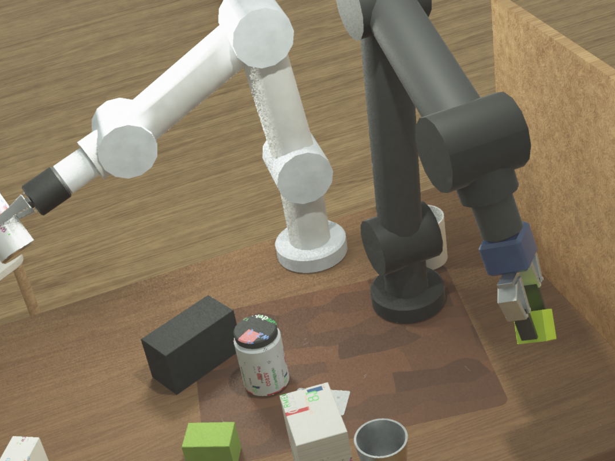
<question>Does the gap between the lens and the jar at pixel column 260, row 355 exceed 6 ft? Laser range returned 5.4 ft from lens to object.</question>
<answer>No.</answer>
